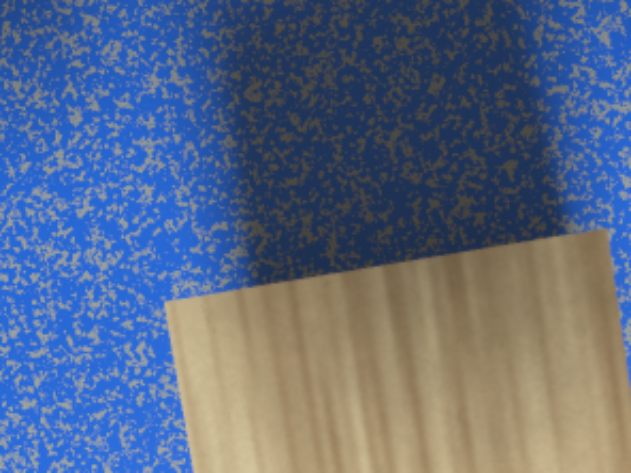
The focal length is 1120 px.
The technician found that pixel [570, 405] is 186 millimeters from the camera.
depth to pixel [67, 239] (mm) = 280
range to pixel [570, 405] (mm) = 186
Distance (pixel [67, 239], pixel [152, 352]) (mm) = 35
